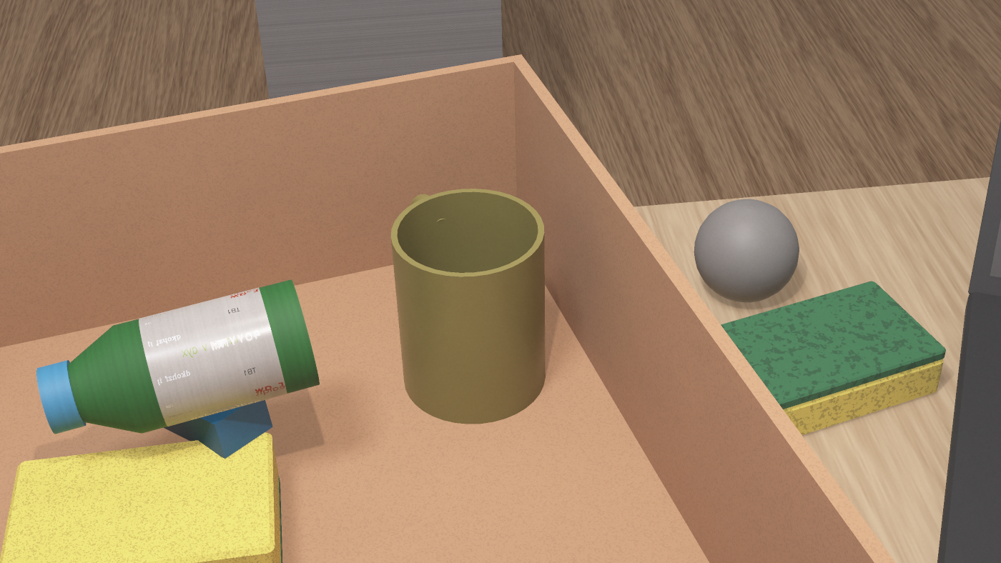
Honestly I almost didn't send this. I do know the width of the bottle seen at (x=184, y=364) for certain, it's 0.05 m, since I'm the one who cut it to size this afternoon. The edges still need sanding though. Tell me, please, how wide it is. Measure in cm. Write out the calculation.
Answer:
Actual size = 5.0 cm (given)
There's nothing to calculate: the width is 5.0 cm.
